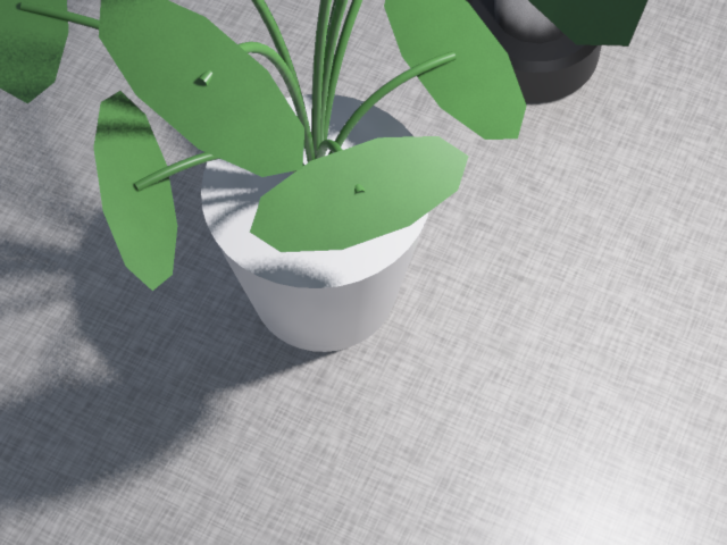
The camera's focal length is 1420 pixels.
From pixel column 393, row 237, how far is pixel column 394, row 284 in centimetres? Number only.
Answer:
3.8
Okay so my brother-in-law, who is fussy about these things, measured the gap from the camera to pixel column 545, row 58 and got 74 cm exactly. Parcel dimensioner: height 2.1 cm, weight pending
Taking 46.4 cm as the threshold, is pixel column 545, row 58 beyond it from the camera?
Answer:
yes
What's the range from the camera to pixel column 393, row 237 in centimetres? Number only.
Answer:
62
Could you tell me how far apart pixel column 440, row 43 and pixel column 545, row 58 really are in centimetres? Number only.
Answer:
16.4
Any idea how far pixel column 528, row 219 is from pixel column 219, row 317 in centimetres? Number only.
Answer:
16.7
